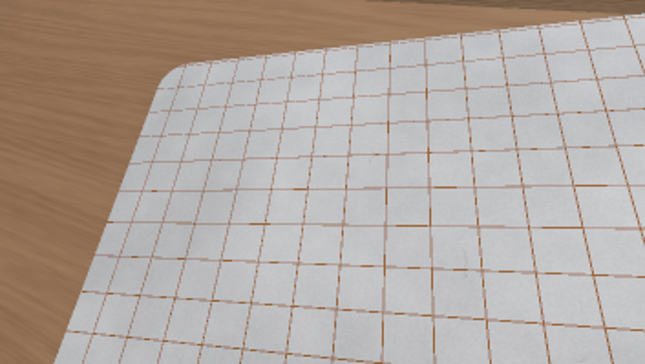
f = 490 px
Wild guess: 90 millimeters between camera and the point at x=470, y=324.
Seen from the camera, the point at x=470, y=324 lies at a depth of 148 millimeters.
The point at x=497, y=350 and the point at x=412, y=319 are 23 millimeters apart.
